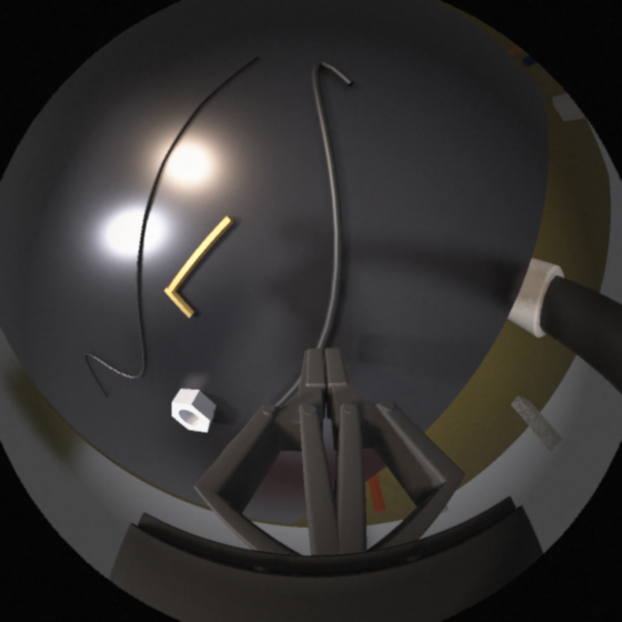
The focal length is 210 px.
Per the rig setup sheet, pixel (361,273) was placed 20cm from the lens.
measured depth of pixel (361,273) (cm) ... 20
